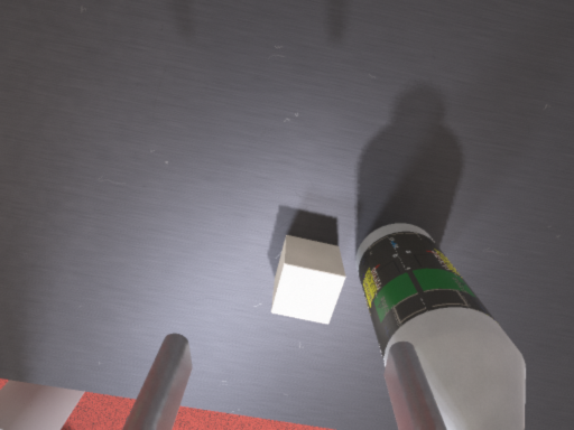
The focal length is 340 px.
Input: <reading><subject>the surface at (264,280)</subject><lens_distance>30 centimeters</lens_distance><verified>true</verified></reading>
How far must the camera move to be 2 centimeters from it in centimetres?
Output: 28 centimeters
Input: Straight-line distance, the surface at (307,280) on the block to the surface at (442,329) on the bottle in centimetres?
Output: 9.9 centimeters
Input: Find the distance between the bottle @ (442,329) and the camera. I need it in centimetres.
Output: 16.7 centimeters
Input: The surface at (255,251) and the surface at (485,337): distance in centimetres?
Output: 17.8 centimeters
